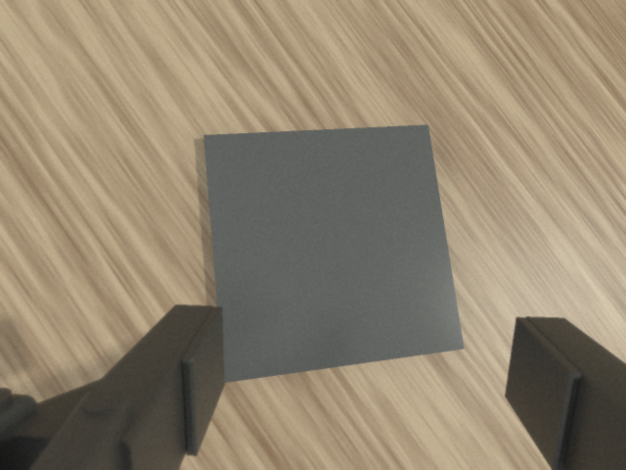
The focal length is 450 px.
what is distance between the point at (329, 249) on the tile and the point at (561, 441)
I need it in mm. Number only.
128
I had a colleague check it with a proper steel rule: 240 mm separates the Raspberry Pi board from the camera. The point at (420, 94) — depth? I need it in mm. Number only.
225
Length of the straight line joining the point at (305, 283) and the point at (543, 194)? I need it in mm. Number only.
130
